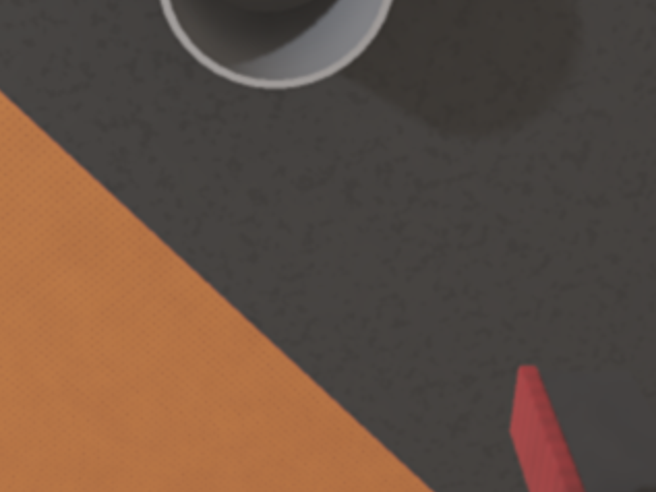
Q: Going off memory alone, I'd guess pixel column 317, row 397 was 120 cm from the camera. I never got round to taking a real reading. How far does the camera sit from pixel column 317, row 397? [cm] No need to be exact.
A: 162 cm.
